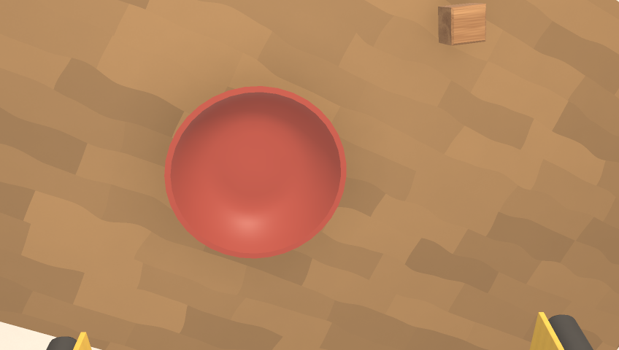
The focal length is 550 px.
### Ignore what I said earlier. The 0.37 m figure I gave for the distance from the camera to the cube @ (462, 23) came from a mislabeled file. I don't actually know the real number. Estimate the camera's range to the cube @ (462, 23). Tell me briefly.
Looks like 0.285 m.

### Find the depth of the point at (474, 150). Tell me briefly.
Maybe 0.331 m.

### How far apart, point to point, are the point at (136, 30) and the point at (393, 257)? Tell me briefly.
roughly 0.198 m

